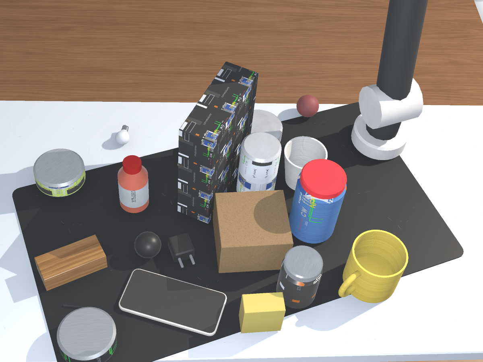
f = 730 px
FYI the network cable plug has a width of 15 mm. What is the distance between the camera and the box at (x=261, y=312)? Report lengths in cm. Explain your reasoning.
True size ≈ 7.1 cm
Endpoints: (239, 314), (285, 310)
Size in pixels = √((285 - 239)² + (314 - 310)²) = 46 px
Depth = focal length · true size / size in pixels = 730 · 7.1 / 46 = 112.7 cm
